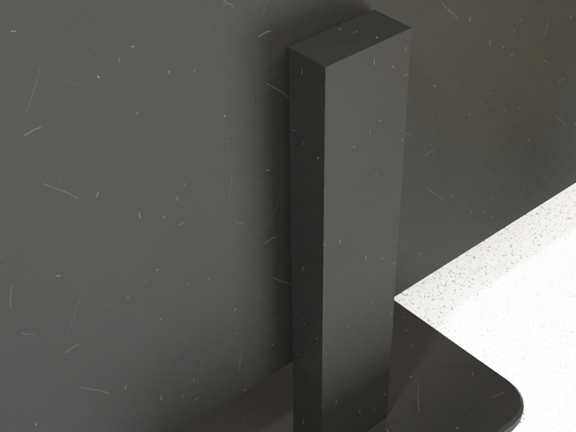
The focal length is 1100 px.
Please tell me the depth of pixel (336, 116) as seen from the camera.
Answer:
Around 0.513 m.
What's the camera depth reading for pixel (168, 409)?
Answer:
Around 0.576 m.
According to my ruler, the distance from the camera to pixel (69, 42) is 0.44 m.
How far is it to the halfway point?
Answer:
0.22 m.
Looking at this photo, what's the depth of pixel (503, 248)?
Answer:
Around 0.858 m.
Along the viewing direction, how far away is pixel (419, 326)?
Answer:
Around 0.775 m.
